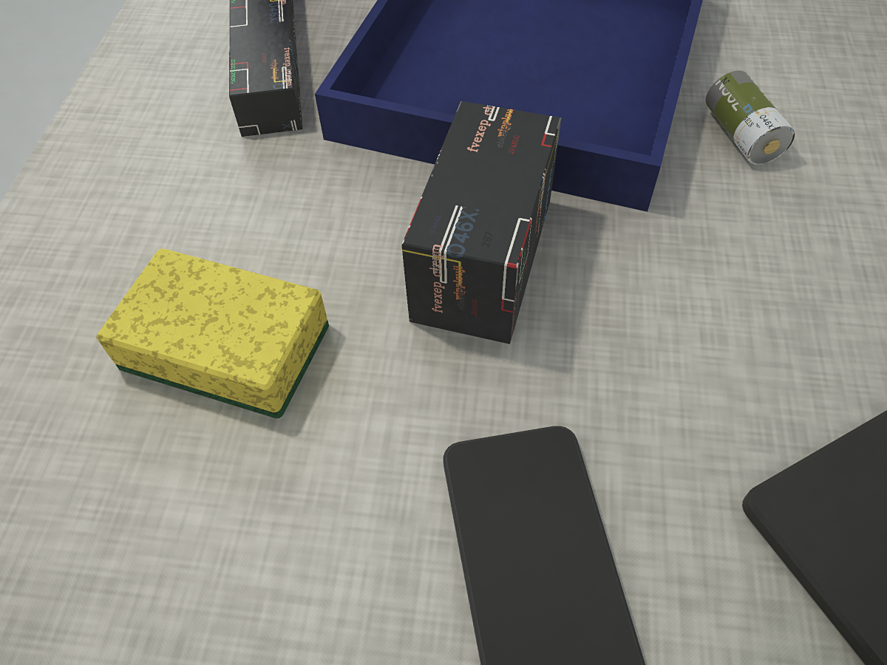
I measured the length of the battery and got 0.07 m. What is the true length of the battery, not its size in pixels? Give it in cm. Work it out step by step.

Real size = 7.0 cm, as given
Answer: 7.0 cm
